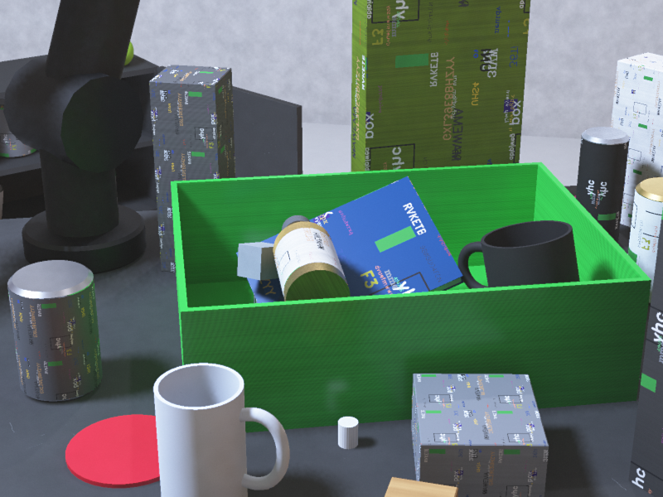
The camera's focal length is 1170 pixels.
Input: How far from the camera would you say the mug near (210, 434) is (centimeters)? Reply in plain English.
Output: About 85cm.
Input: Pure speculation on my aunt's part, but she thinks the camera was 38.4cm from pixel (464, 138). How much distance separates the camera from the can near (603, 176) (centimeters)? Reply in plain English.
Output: The depth is 130.9cm.
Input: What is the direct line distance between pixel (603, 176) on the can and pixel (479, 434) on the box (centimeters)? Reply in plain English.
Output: They're about 50.7cm apart.
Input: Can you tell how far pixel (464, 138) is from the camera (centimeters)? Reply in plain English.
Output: I'd estimate 136.5cm.
